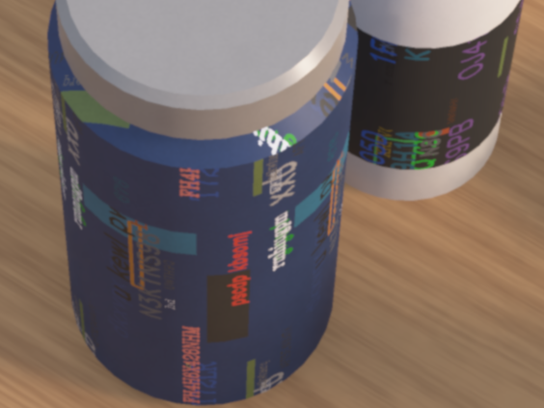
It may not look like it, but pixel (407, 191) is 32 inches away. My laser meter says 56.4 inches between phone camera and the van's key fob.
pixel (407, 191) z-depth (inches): 32
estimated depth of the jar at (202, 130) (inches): 25.2
